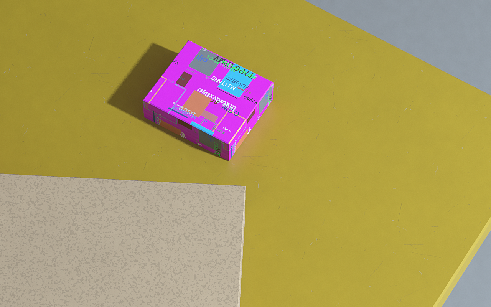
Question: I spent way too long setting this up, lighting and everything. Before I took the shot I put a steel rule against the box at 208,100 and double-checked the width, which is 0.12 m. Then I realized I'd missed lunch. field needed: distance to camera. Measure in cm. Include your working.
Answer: Real span ≈ 12.0 cm (from the question)
Edge pixels: (161, 75), (255, 123)
Span in pixels = √((255 - 161)² + (123 - 75)²) = 106 px
Focal length ≈ 1660 px
Depth = focal length · real span / span in pixels = 1660 · 12.0 / 106 = 187.9 cm
